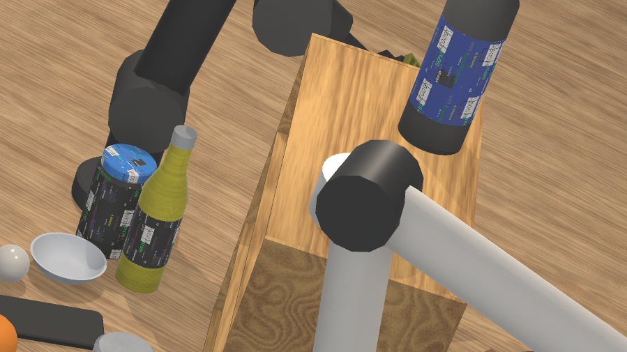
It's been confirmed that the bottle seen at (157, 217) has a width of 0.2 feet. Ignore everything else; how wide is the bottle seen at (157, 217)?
0.2 feet
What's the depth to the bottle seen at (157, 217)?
9.5 feet
